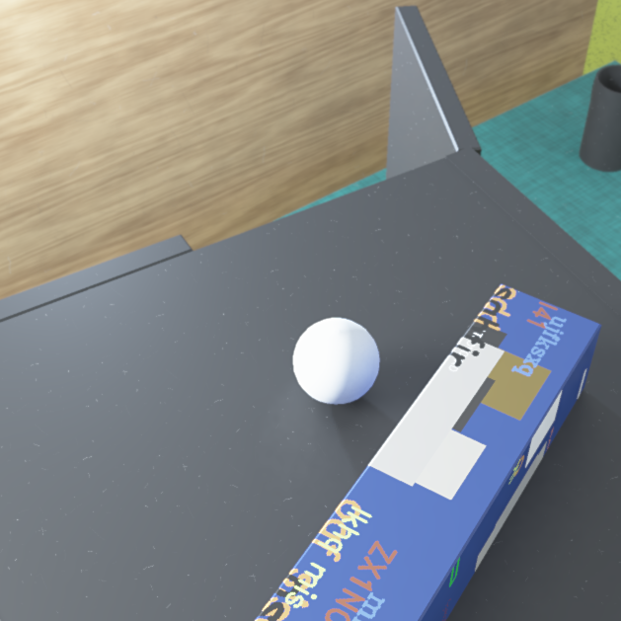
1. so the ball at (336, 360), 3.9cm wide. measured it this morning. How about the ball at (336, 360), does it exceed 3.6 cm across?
Yes.
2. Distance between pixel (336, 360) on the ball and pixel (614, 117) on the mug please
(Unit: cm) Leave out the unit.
111.8
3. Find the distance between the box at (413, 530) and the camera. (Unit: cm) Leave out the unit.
40.8
